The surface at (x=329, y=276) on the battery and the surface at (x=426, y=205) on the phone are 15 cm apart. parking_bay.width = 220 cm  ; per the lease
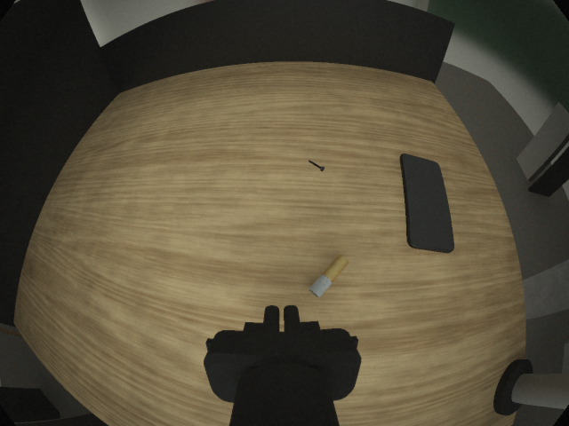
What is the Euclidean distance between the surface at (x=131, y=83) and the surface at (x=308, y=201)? 67.8 cm
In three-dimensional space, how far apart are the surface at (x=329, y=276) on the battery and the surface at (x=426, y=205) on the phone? 15 cm
